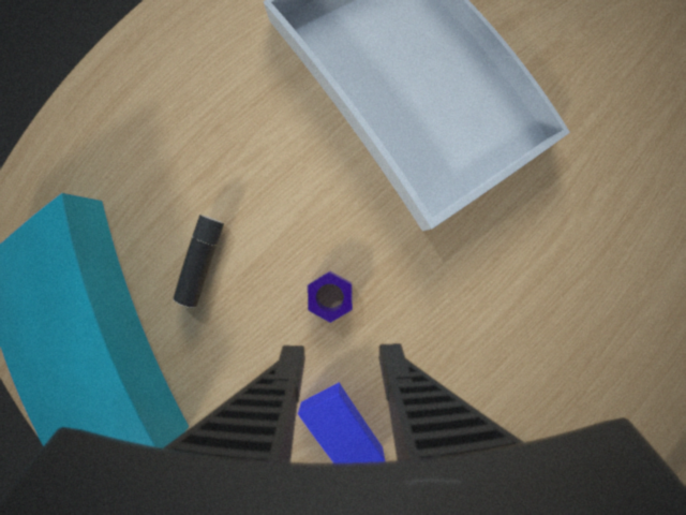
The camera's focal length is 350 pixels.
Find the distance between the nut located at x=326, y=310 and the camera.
Depth: 24.9 cm.
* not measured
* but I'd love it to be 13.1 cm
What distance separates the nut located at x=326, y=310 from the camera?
Estimated at 24.9 cm.
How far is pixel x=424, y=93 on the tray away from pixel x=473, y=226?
Around 11.5 cm, point to point.
